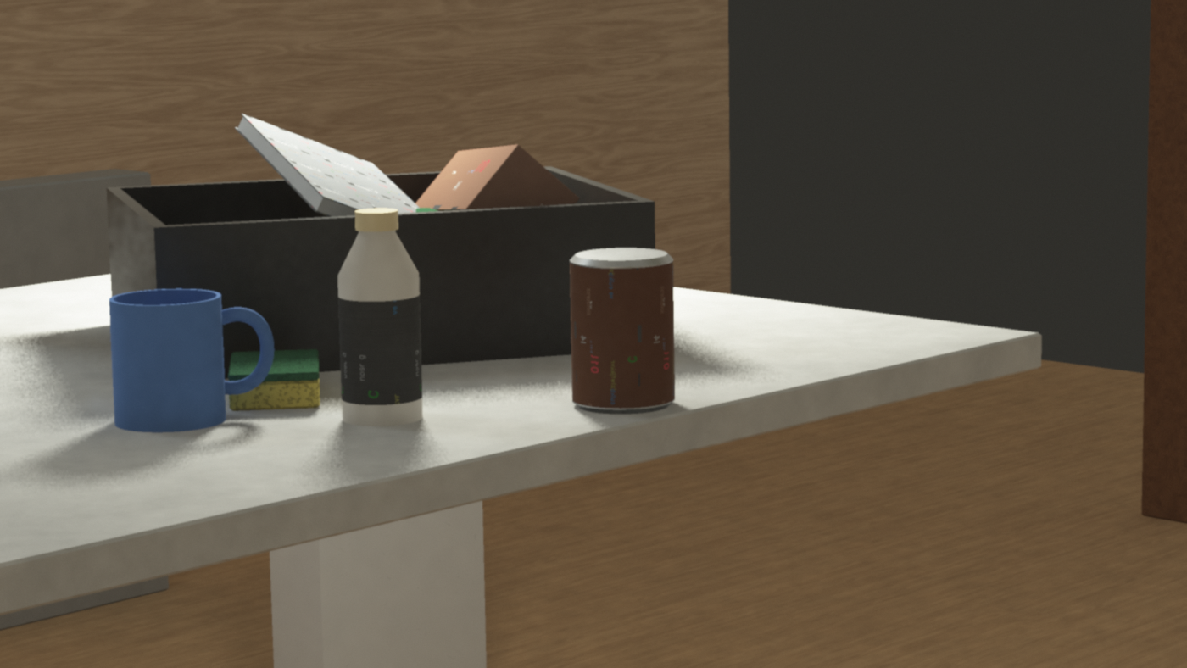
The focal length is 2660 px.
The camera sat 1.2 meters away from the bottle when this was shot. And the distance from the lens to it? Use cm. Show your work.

Distance from the camera ≈ 120.0 cm, as given
Answer: 120.0 cm
